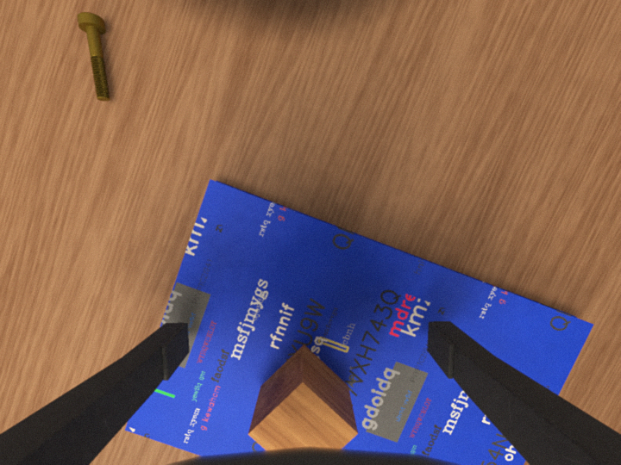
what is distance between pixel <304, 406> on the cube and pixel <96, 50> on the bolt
165 mm.
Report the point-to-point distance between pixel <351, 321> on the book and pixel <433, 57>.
123 mm.
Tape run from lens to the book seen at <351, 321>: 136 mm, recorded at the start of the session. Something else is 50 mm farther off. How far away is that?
186 mm.
